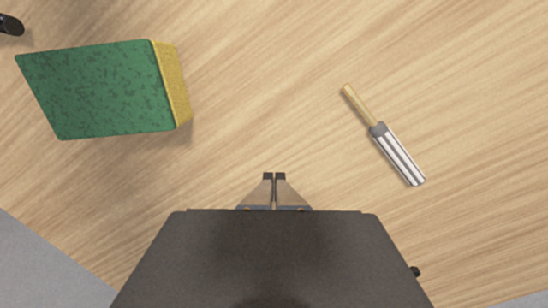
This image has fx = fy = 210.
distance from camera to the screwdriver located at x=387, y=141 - 7.1 inches
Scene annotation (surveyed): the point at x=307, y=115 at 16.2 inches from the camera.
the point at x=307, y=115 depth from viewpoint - 16.2 inches
